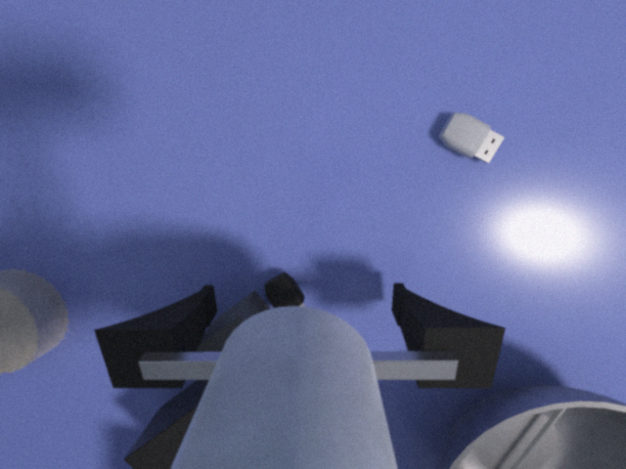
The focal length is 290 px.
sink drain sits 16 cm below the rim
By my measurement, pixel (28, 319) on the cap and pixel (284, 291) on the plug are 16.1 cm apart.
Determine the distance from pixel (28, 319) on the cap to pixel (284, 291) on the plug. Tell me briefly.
16.1 cm, as you mentioned.

